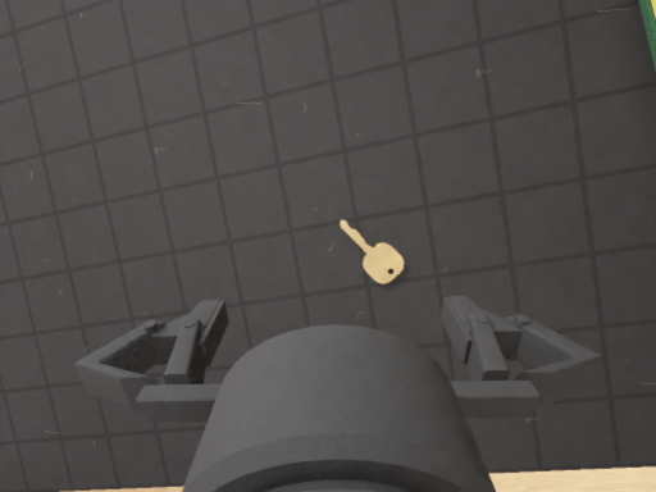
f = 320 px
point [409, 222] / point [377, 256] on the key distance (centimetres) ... 3
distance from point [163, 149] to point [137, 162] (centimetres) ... 2
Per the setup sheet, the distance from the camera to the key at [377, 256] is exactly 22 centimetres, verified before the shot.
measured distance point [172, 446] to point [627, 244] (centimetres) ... 36
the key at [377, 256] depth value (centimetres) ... 22
